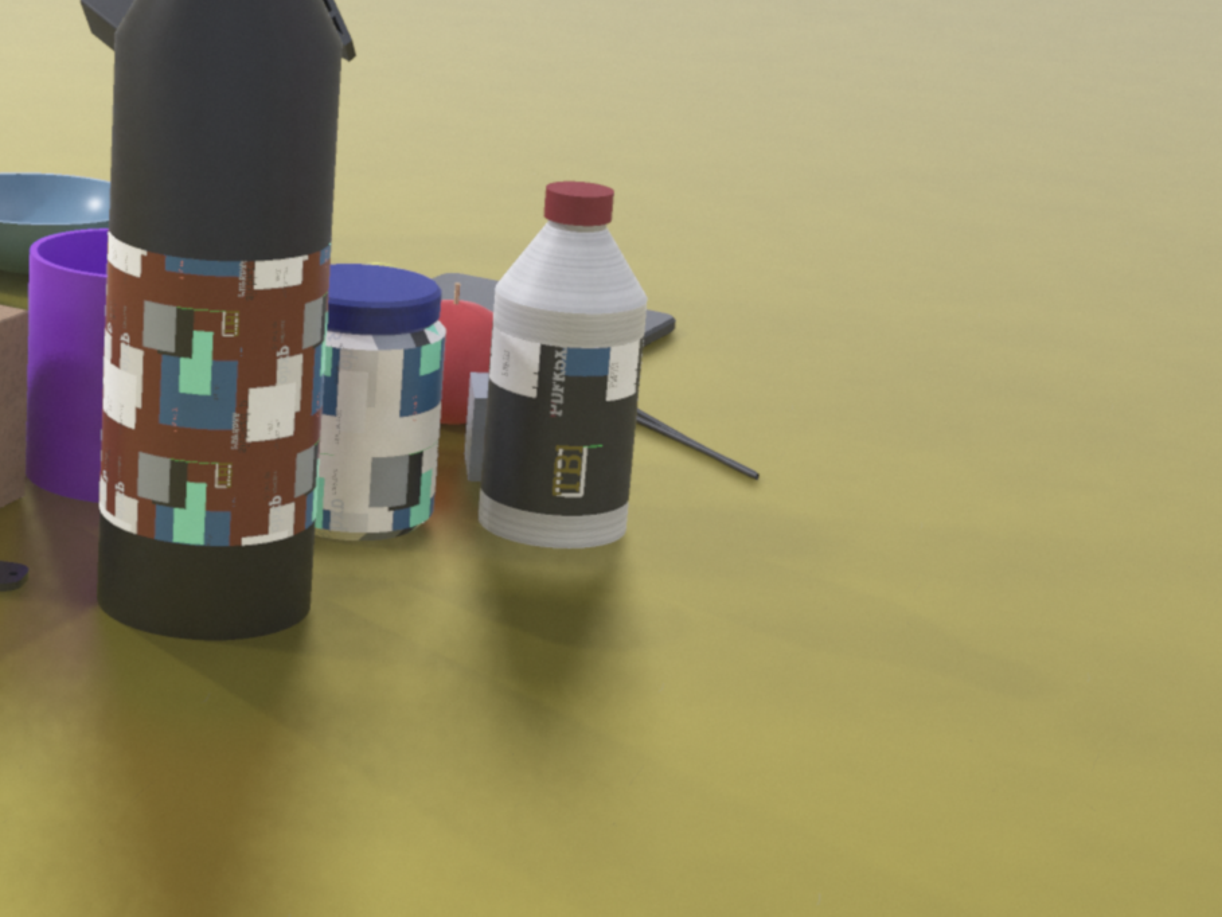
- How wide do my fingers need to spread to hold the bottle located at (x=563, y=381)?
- 0.07 m.
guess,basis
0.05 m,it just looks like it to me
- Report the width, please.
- 0.07 m.
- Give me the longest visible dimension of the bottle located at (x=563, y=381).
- 0.16 m.
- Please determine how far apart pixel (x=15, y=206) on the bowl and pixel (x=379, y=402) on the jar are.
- 0.55 m.
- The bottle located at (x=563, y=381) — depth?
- 1.24 m.
